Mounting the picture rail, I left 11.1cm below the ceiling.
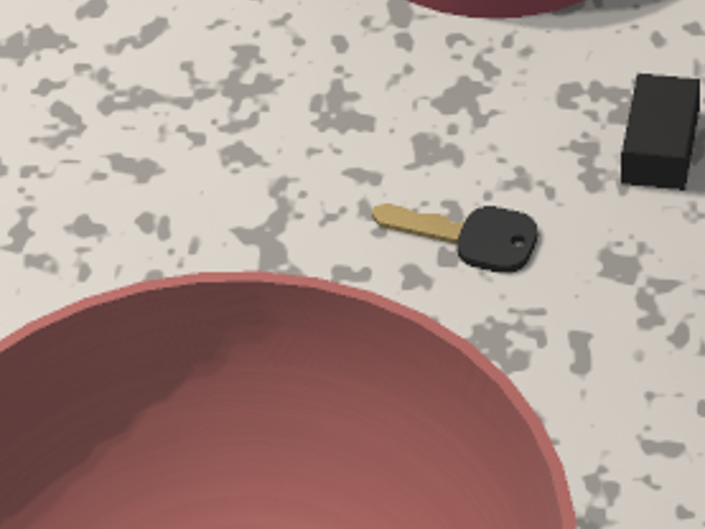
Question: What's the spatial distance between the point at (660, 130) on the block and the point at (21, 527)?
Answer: 20cm

